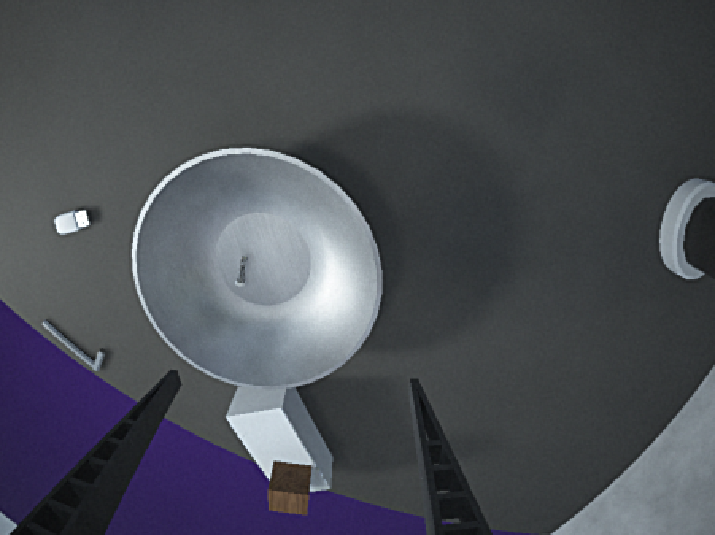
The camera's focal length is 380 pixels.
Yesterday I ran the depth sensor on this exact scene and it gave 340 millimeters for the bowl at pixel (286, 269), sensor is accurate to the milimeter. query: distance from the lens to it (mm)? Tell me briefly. The stated value is 340 millimeters.
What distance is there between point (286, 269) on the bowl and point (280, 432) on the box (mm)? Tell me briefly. It comes to 163 millimeters.
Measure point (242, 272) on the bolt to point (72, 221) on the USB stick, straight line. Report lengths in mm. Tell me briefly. I get 193 millimeters.
